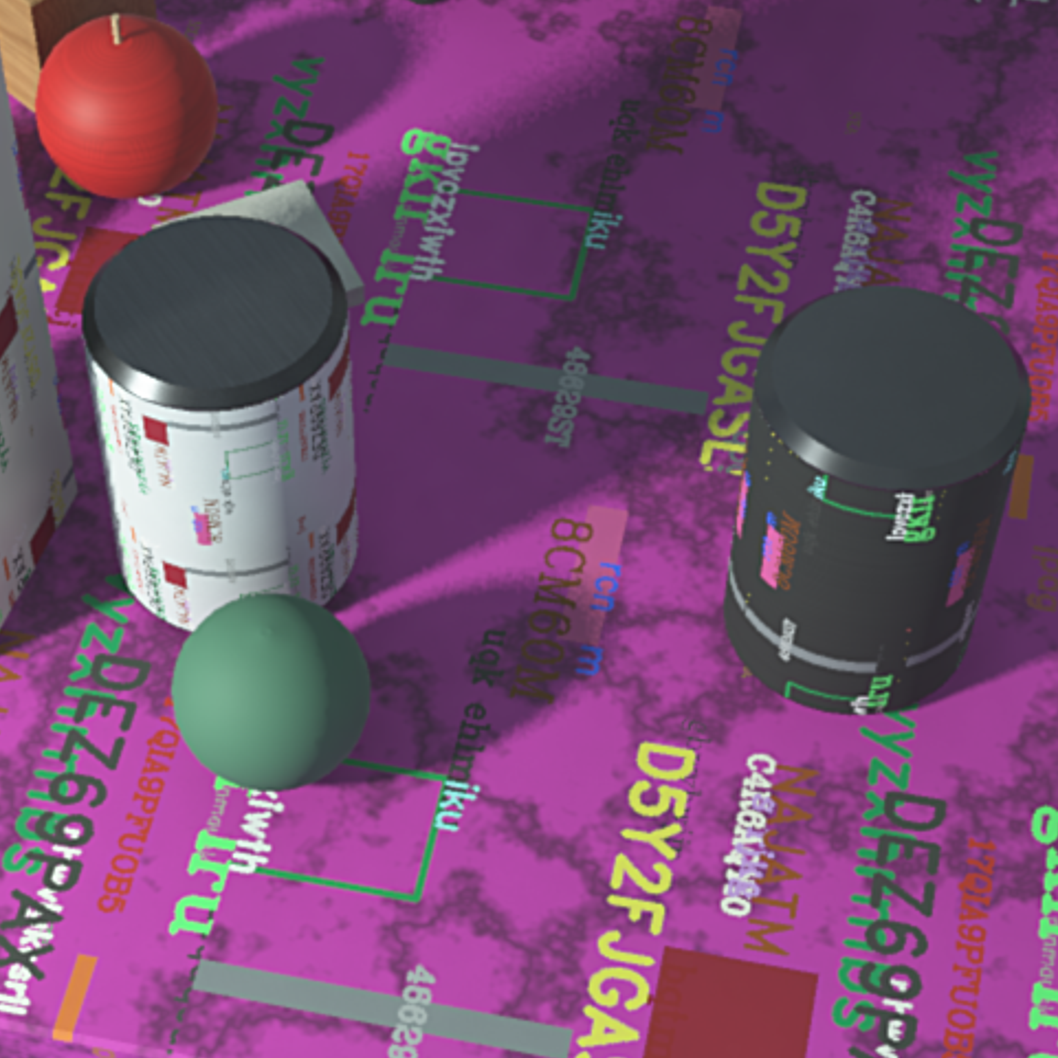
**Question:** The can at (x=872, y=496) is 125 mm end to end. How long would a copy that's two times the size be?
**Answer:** That comes to 250 mm.

